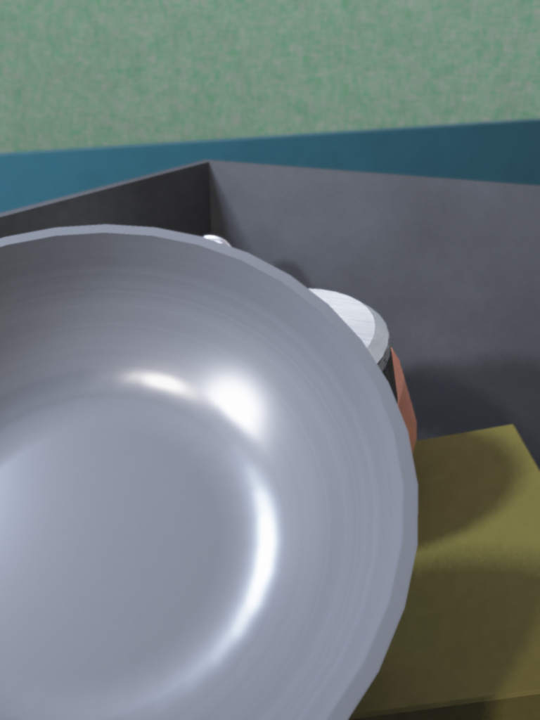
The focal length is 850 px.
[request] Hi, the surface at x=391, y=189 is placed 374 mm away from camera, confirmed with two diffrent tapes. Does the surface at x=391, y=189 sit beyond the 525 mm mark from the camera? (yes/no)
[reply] no
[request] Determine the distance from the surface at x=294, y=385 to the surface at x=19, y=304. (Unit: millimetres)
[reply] The direct distance between the surface at x=294, y=385 and the surface at x=19, y=304 works out to 68 mm.
